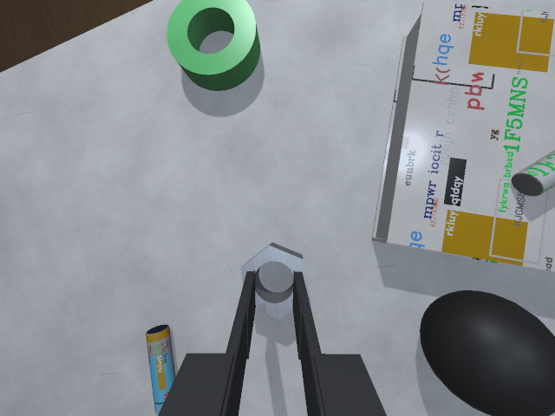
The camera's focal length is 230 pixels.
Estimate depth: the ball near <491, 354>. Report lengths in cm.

10 centimetres.

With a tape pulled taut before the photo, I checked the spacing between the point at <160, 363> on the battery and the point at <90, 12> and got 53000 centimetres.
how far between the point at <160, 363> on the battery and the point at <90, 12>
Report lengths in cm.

Roughly 184.5 centimetres. The 53000 centimetres figure must have the wrong number or unit.

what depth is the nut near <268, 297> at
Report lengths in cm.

14.6 centimetres.

